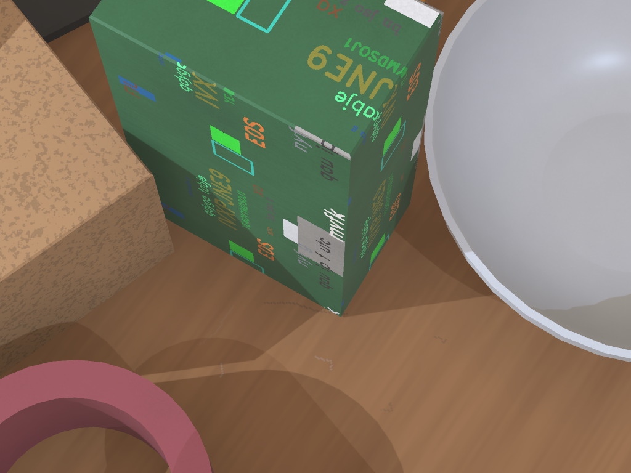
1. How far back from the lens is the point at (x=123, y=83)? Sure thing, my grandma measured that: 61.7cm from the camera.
61.7cm
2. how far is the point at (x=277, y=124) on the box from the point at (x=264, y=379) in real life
21.7cm
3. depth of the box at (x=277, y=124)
56cm
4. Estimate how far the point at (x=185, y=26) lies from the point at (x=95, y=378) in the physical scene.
19.5cm
